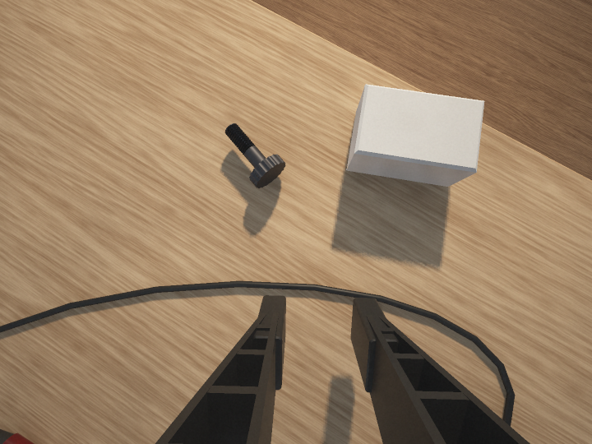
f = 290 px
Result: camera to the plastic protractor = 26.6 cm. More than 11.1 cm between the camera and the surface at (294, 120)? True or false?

true

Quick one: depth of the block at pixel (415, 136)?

about 12.6 cm

